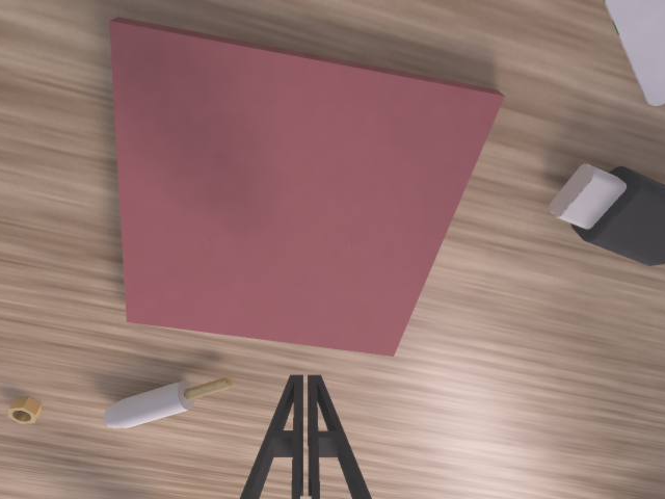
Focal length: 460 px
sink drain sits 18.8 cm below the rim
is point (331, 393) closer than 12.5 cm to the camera no
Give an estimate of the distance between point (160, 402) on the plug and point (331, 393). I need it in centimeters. It's about 6.2 cm.
